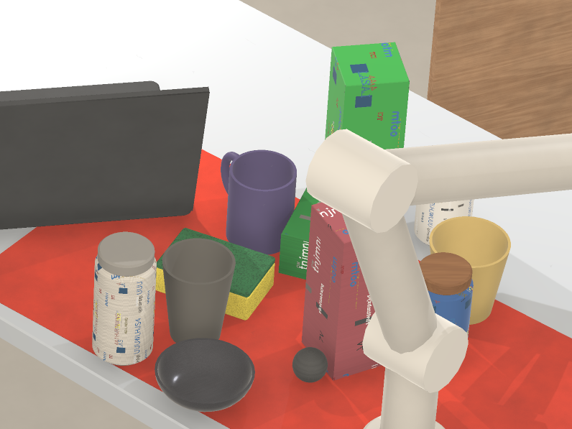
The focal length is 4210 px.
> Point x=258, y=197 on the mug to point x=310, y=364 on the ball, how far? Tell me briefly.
Just about 0.23 m.
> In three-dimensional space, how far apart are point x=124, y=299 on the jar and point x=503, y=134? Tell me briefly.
About 1.24 m.
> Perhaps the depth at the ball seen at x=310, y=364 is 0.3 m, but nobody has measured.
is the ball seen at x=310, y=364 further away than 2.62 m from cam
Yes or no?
Yes
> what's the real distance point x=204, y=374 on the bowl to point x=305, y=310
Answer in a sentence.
My estimate is 0.13 m.
